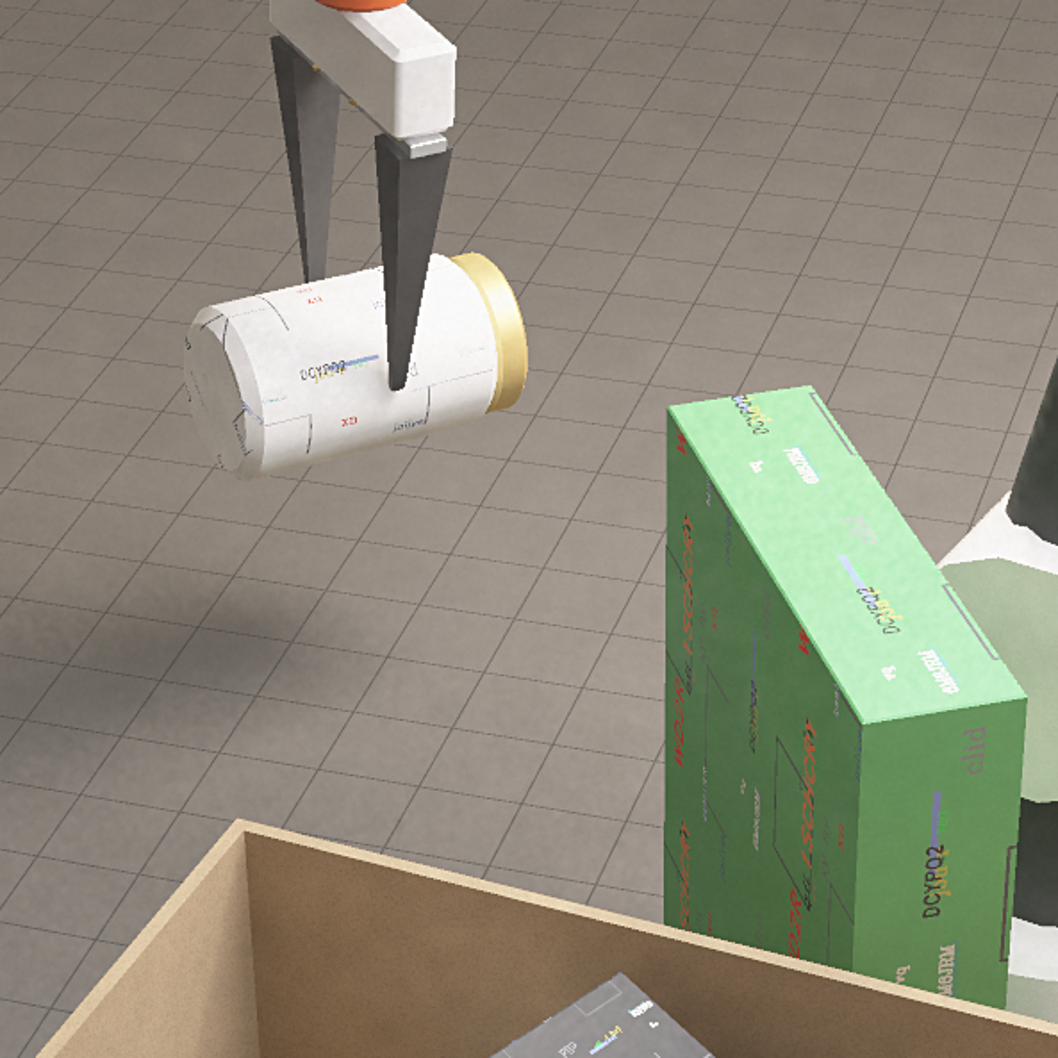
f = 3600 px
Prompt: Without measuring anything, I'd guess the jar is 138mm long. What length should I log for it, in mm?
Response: 149mm

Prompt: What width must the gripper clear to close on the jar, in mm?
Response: 75mm

